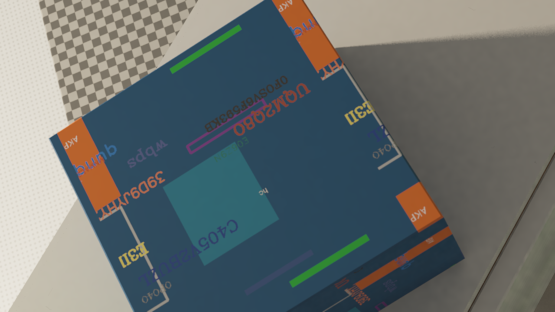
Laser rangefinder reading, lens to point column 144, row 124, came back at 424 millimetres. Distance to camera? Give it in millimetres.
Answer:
424 mm
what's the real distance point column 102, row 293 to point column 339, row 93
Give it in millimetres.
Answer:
145 mm
